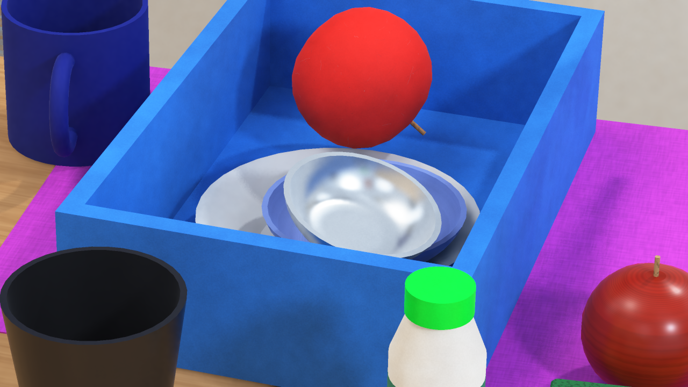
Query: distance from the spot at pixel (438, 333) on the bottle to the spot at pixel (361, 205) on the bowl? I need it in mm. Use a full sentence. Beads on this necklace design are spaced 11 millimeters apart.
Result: In the real scene, the spot at pixel (438, 333) on the bottle and the spot at pixel (361, 205) on the bowl are separated by 205 millimeters, point to point.
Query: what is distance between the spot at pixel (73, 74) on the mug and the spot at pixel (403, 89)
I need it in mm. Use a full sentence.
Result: The direct distance between the spot at pixel (73, 74) on the mug and the spot at pixel (403, 89) works out to 178 millimeters.
